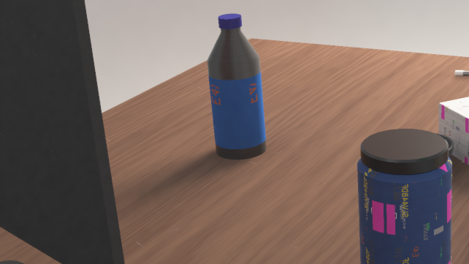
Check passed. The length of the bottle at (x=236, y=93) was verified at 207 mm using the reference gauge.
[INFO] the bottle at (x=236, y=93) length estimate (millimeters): 207
